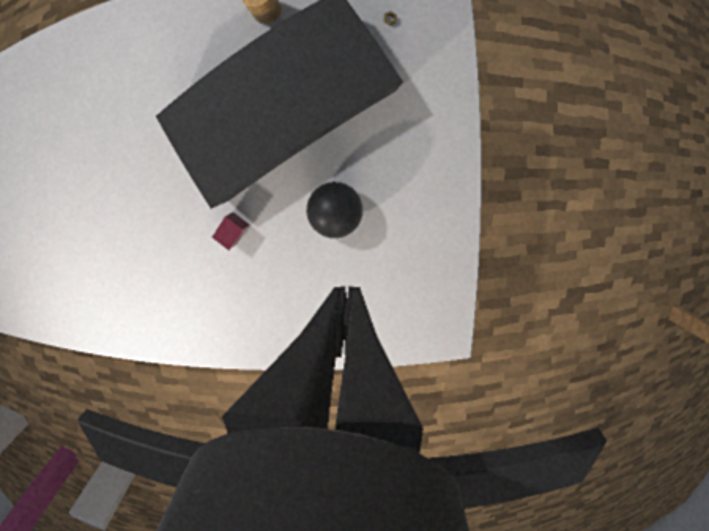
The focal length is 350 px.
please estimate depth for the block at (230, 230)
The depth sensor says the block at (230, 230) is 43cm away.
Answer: That's given as 43cm.
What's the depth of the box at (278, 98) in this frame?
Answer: 35cm from the camera.
